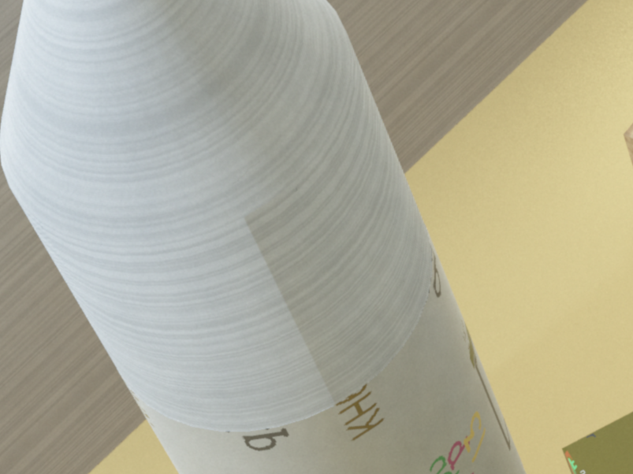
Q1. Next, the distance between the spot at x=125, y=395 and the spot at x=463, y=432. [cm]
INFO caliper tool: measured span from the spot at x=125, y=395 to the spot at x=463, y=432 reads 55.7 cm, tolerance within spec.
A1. 55.7 cm

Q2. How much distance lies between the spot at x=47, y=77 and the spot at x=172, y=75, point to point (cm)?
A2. Straight line: 3 cm.

